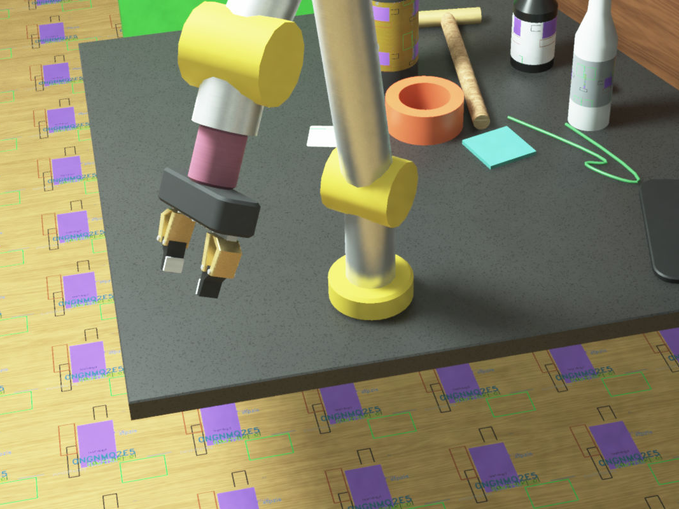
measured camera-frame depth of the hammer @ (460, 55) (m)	2.14
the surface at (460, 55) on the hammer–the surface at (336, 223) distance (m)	0.44
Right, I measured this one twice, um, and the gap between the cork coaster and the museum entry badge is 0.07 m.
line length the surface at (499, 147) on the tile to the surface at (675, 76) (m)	0.33
